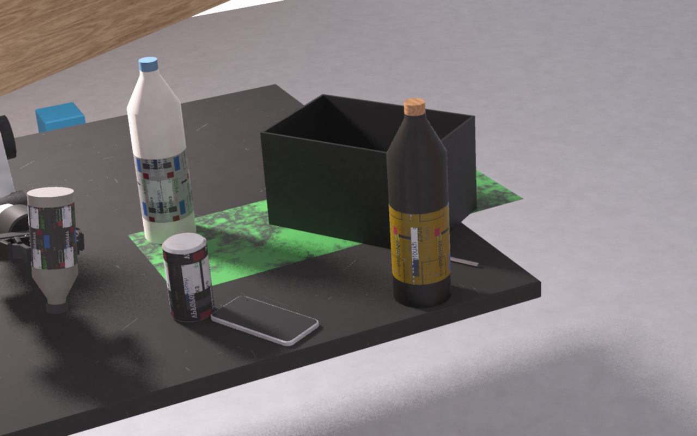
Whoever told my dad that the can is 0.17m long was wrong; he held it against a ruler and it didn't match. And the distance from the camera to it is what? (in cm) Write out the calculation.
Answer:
Actual size ≈ 13.3 cm
Endpoints: (182, 233), (194, 322)
Size in the image = √((194 − 182)² + (322 − 233)²) = 90 px
Focal length ≈ 1290 px
Distance = focal length × actual size / size in the image = 1290 × 13.3 / 90 = 190.6 cm
